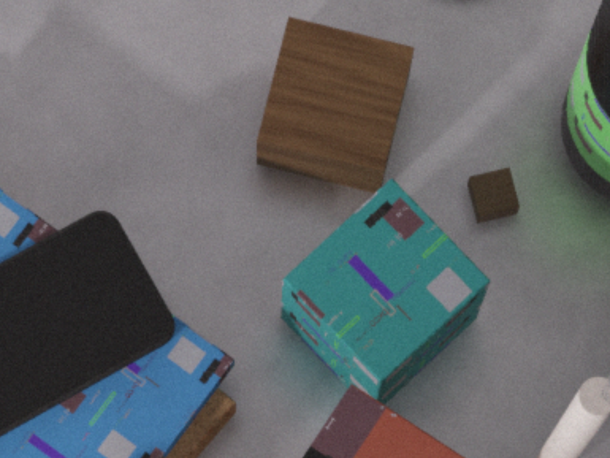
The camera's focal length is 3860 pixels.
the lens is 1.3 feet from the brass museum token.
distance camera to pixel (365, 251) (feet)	6.1
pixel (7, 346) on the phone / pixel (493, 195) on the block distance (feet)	0.9
